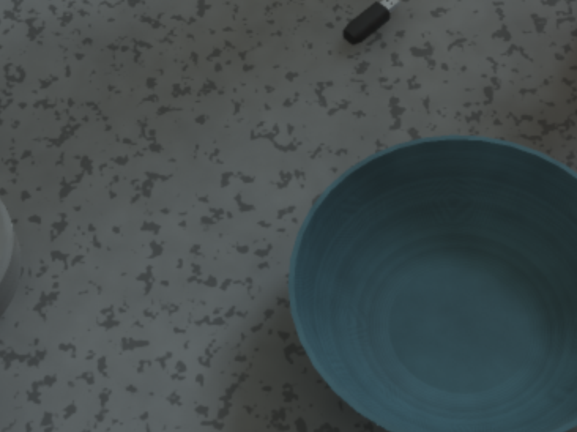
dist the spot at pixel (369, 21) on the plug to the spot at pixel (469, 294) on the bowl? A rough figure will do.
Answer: 20 centimeters
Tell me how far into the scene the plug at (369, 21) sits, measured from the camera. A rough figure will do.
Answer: 92 centimeters
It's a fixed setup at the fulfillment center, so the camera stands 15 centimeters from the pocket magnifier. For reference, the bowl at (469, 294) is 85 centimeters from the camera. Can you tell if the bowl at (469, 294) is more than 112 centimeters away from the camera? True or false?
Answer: false
